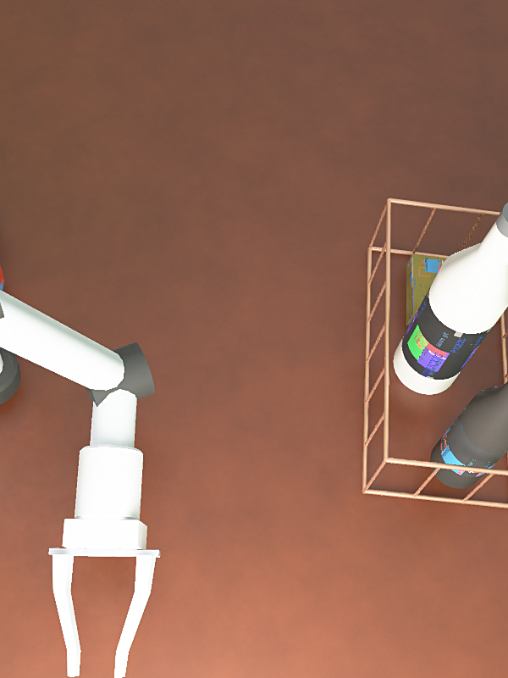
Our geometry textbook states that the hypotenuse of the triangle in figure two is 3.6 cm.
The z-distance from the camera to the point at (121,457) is 81.1 cm.
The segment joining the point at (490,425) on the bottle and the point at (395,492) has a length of 16 cm.
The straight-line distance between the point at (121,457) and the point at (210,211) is 40.9 cm.
